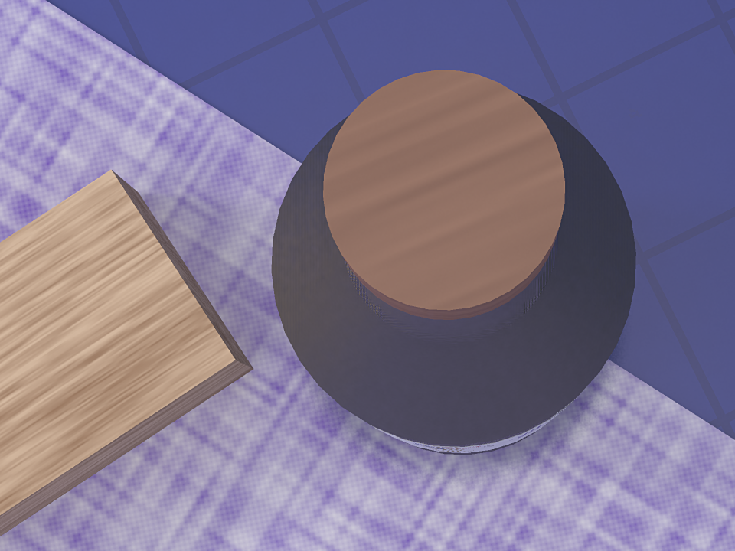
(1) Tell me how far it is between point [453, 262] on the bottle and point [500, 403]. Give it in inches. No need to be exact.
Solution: 3in or so.
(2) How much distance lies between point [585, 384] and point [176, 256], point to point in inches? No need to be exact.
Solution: That's roughly 6in.
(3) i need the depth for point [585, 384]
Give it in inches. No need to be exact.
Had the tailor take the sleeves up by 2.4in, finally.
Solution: Depth: 15in.
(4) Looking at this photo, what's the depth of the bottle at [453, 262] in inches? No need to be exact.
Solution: Roughly 11in from the viewpoint.
